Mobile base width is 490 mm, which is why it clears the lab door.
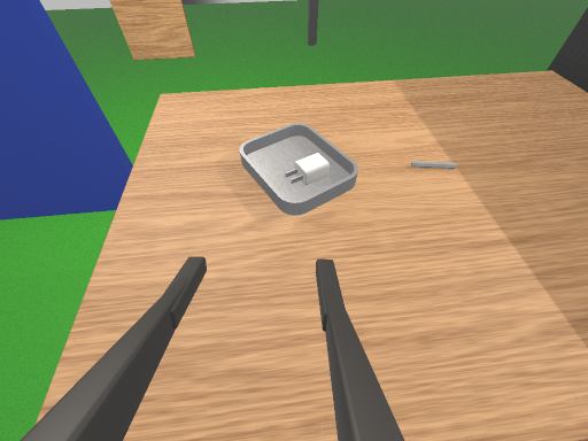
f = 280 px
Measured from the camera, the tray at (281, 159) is 368 mm away.
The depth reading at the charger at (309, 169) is 322 mm.
